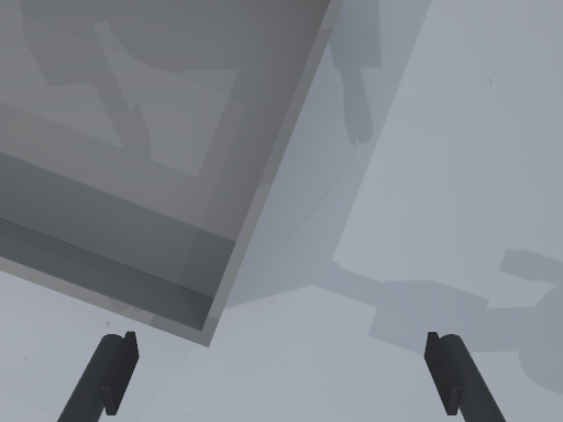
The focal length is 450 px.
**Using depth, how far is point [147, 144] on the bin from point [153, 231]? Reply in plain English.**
From point [147, 144] on the bin to point [153, 231] it is 36 mm.

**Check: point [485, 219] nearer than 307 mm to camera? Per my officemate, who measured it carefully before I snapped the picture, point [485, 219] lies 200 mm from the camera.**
yes

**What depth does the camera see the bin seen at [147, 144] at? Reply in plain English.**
The camera is separated from the bin seen at [147, 144] by 189 mm.

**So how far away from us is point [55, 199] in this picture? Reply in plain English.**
In camera coordinates, point [55, 199] has a depth of 187 mm.

